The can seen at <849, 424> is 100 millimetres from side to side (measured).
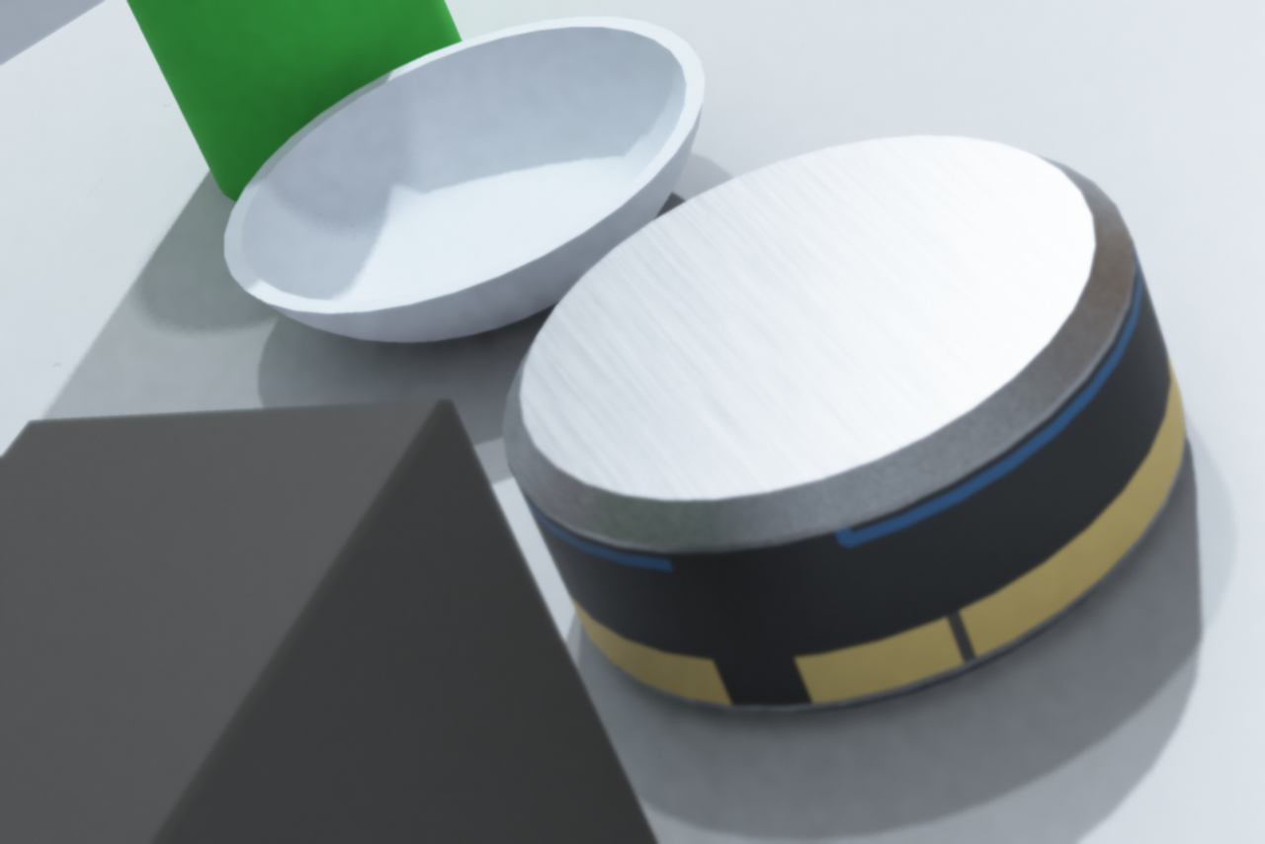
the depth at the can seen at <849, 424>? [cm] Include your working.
True size = 10.0 cm, as given
Opposite edges: (553, 563), (1147, 289)
Size in the image = √((1147 - 553)² + (563 - 289)²) = 654 px
Focal length ≈ 3240 px
Depth = focal length · true size / size in the image = 3240 · 10.0 / 654 = 49.5 cm
